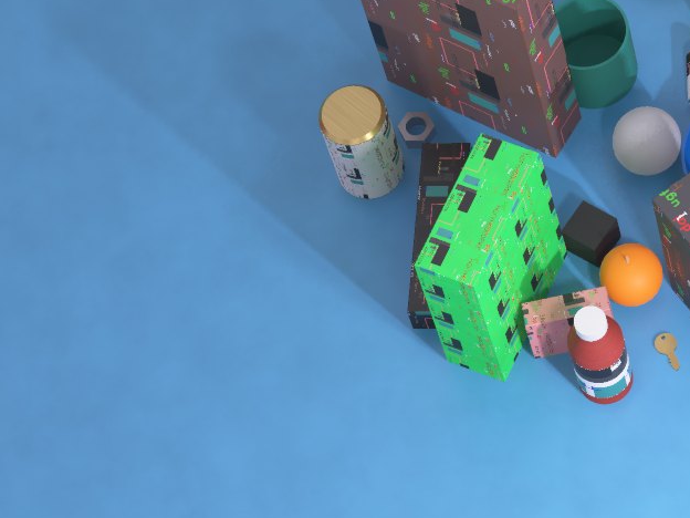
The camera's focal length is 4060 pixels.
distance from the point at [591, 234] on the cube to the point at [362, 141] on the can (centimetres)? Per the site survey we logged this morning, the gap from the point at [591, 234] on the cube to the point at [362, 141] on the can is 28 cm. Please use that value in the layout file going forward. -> 28 cm
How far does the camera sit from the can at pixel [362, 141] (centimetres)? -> About 459 cm
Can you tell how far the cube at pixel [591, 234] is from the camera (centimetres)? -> About 460 cm
